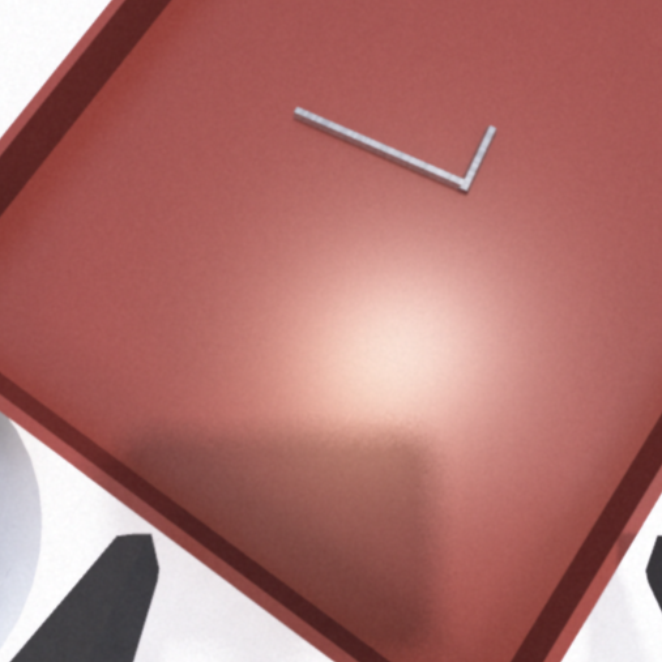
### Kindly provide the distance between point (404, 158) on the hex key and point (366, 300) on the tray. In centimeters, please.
3.8 centimetres

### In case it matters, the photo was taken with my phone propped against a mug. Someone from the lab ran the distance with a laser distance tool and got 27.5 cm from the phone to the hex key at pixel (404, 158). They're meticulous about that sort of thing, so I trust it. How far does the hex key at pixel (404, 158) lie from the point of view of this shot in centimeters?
27.5 centimetres

